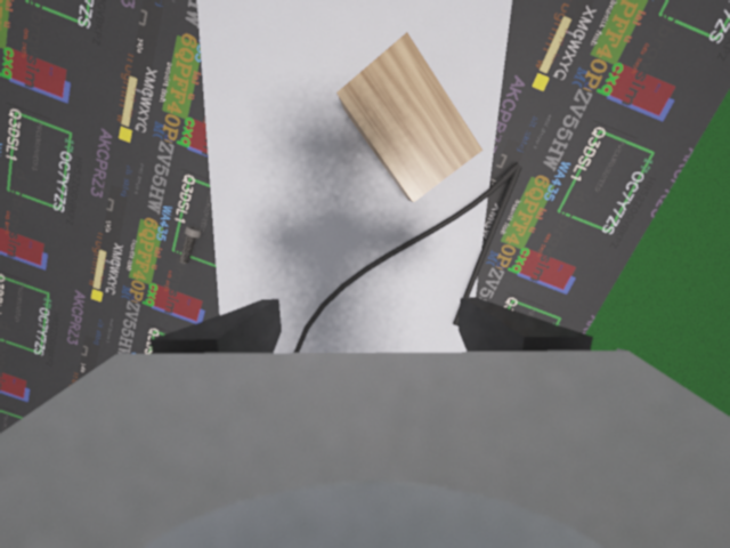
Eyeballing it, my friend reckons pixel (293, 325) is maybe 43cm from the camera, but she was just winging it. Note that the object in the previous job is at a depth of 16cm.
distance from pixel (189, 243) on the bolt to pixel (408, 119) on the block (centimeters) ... 21
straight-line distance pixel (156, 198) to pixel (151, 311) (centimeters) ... 11
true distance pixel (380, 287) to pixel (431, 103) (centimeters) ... 15
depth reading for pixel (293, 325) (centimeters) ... 31
